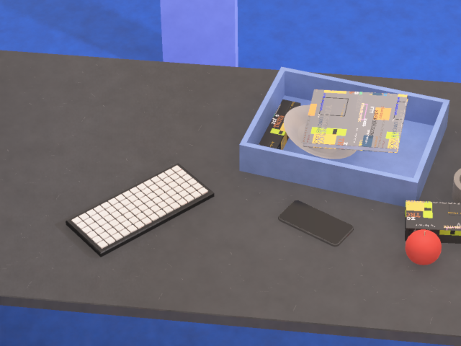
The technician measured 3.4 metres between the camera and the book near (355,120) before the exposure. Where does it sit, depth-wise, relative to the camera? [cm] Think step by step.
Depth ≈ 340.0 cm (your figure)
So the depth is 340.0 cm.
